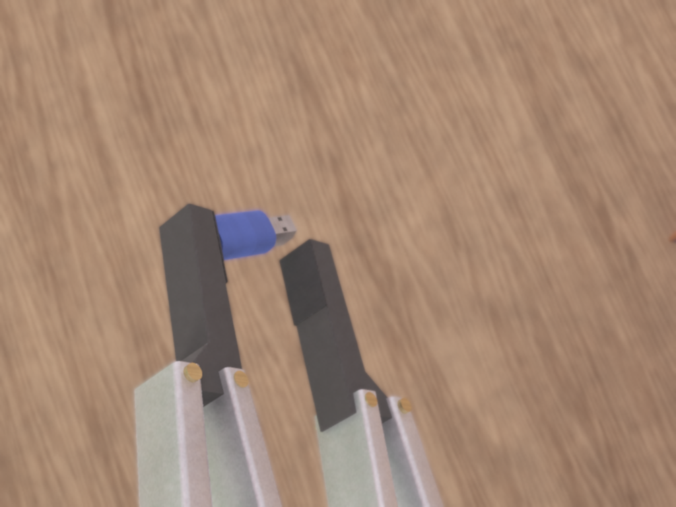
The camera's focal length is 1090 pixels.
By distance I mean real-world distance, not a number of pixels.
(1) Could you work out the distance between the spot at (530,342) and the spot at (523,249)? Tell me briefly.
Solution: Roughly 14.6 centimetres.
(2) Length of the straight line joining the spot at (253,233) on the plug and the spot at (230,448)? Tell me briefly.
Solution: About 7.1 centimetres, straight-line.
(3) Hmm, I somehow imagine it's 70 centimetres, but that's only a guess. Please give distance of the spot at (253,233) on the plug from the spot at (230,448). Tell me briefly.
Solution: Around 7.1 centimetres.
